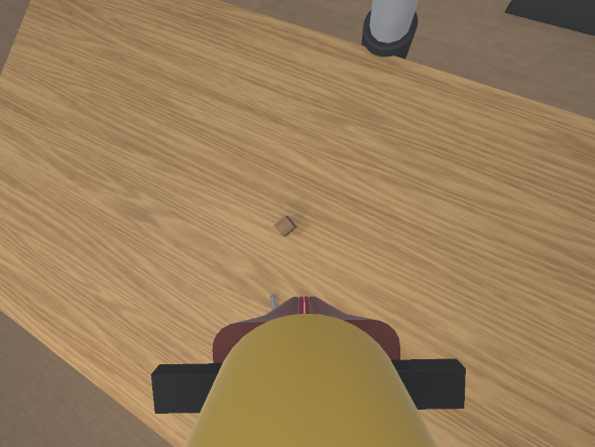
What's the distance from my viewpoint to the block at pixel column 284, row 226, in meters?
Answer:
0.432
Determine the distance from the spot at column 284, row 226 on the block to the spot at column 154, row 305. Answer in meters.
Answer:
0.329
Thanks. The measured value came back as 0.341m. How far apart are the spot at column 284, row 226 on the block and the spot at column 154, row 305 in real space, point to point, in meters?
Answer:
0.341
